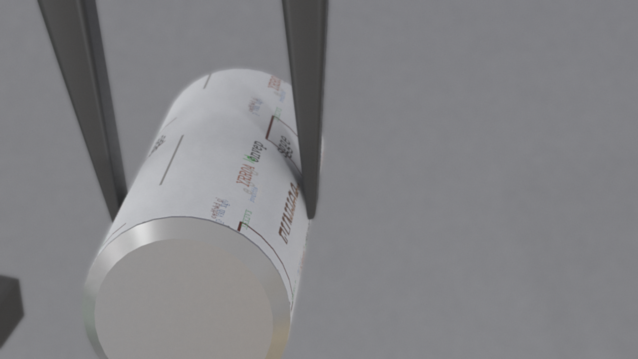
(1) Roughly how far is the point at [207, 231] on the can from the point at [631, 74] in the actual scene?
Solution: About 2035 millimeters.
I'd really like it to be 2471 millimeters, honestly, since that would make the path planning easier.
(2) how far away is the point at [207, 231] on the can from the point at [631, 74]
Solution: About 2035 millimeters.
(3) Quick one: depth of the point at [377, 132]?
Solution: About 2232 millimeters.
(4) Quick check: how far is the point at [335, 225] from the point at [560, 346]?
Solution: About 354 millimeters.
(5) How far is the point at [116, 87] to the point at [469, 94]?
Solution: About 519 millimeters.
